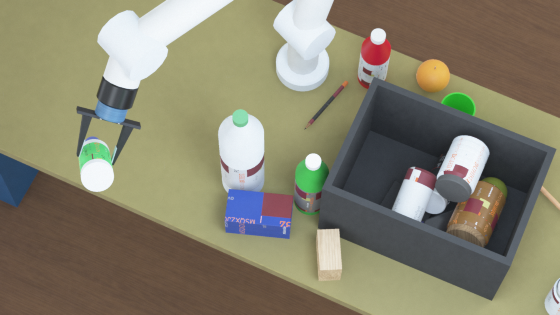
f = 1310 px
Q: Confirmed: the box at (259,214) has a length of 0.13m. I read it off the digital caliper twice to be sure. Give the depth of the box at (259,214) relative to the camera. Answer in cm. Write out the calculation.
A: Physical size = 13.0 cm (as stated)
Edges: (226, 210), (291, 217)
Size in the image = sqrt((291 - 226)**2 + (217 - 210)**2) = 65 px
Distance = focal length * physical size / size in the image = 1310 * 13.0 / 65 = 262.0 cm
